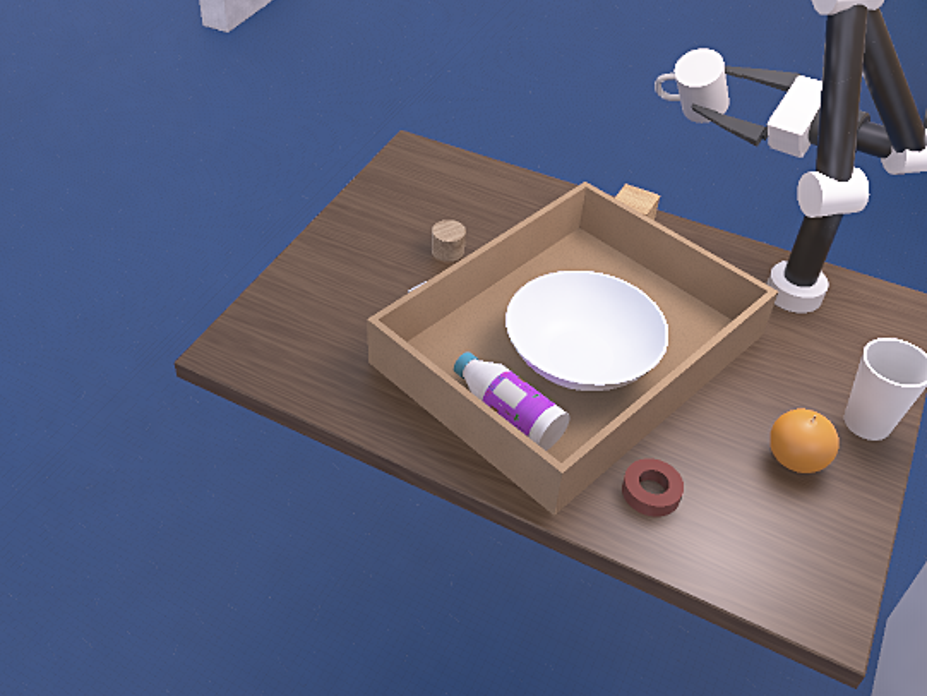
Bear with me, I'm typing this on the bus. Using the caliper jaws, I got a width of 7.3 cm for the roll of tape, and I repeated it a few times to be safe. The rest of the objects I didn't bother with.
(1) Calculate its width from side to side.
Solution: 7.3 cm
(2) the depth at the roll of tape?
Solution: about 124.2 cm
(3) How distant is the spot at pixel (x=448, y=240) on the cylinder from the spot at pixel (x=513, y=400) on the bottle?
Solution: about 35.6 cm
